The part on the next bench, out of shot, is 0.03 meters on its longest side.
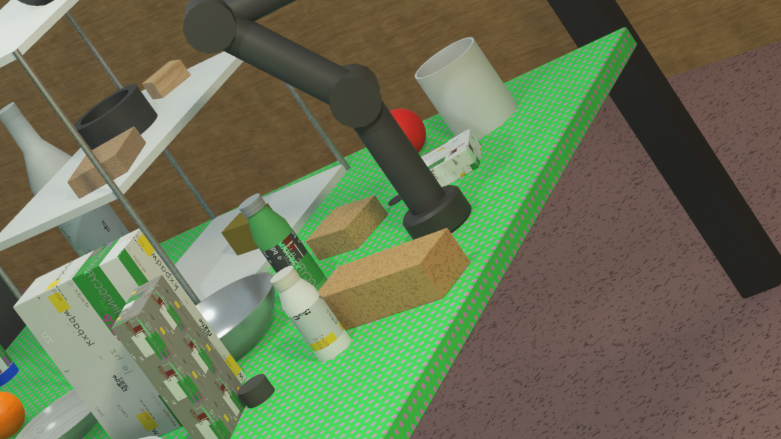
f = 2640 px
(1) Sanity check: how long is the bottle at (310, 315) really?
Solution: 0.11 meters.
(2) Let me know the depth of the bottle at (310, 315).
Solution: 2.9 meters.
